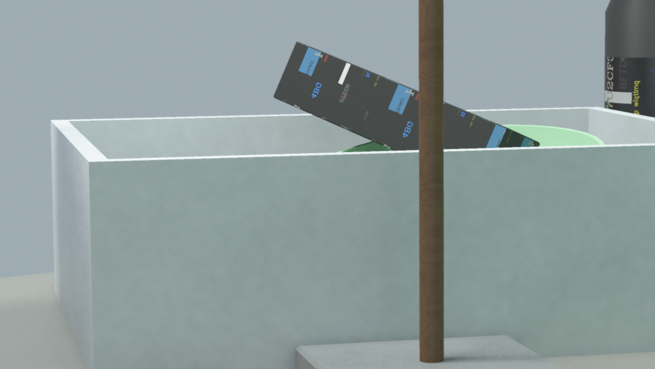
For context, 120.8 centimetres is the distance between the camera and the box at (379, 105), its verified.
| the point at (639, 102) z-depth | 150.2 centimetres |
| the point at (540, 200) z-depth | 105.3 centimetres |
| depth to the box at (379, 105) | 120.8 centimetres |
